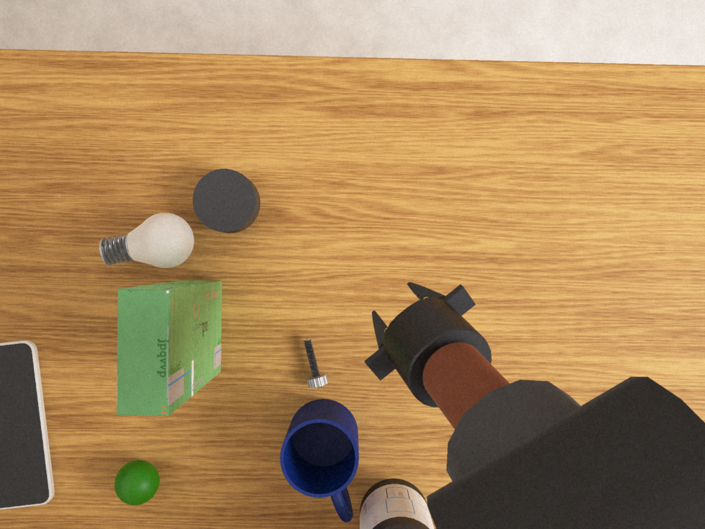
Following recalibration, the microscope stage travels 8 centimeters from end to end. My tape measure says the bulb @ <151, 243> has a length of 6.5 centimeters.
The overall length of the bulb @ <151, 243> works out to 6.5 centimeters.
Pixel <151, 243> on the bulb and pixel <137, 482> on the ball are 16.6 centimeters apart.
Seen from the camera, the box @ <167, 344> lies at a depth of 33 centimeters.
